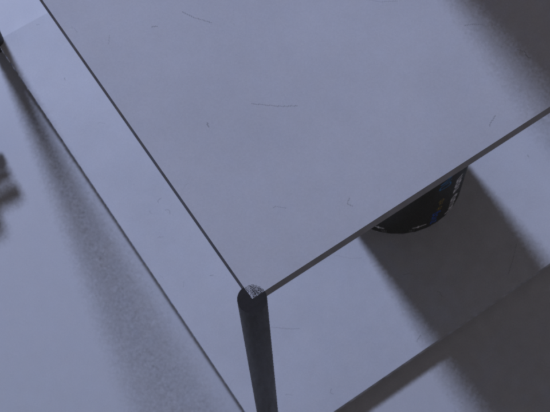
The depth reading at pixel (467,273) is 0.6 meters.
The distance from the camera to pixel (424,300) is 0.59 meters.
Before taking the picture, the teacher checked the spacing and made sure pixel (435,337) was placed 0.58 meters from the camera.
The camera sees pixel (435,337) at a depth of 0.58 meters.
